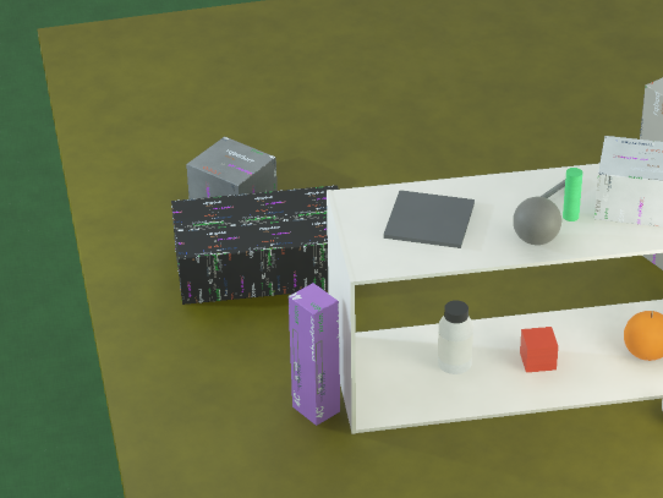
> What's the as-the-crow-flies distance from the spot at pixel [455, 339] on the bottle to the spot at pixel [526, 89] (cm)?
70
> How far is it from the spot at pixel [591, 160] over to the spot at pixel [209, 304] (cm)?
64
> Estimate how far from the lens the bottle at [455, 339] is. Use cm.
225
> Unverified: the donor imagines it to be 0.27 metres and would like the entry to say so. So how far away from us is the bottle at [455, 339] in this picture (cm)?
225
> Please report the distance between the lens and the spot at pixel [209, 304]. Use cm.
241
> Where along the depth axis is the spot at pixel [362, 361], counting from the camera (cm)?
231
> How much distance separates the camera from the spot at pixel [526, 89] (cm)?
283
